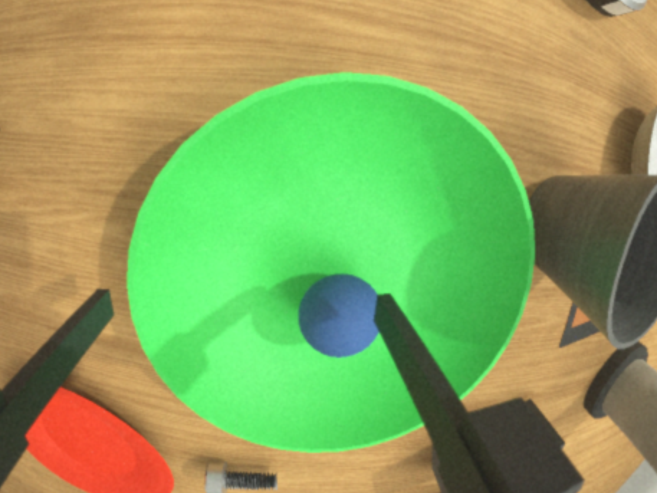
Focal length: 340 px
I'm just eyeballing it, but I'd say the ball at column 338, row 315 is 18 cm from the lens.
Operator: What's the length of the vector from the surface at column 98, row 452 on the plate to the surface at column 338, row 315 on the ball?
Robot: 25.1 cm
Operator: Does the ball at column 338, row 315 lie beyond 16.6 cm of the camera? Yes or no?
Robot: no
